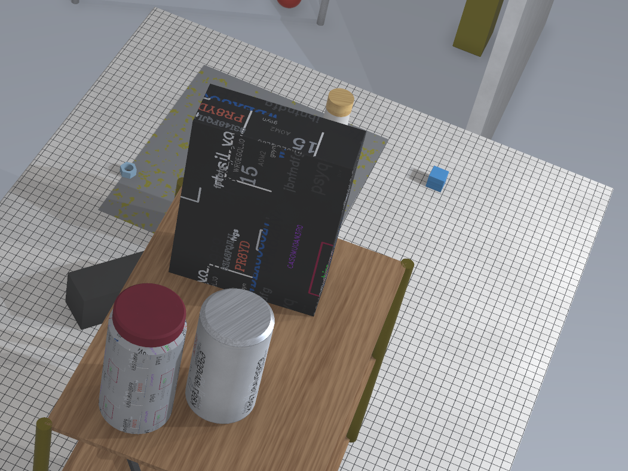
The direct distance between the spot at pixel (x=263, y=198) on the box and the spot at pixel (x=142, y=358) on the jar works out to 0.2 m.
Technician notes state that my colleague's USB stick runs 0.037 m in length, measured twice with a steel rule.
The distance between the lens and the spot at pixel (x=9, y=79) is 3.5 m.
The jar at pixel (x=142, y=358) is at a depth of 1.3 m.
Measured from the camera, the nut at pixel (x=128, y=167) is 2.1 m away.
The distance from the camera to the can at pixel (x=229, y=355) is 1.4 m.
